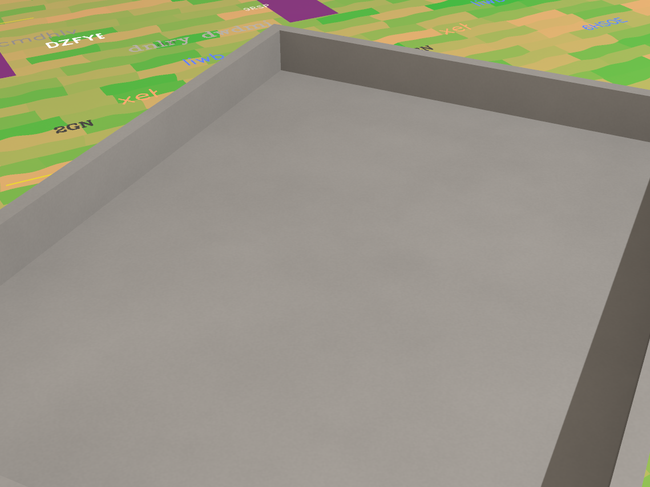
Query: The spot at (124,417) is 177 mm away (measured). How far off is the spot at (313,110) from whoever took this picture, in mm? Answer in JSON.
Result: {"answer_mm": 291}
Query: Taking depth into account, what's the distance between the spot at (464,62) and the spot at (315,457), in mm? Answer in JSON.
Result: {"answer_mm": 160}
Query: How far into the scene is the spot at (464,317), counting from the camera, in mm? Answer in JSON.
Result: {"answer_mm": 203}
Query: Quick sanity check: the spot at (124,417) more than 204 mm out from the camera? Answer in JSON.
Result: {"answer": false}
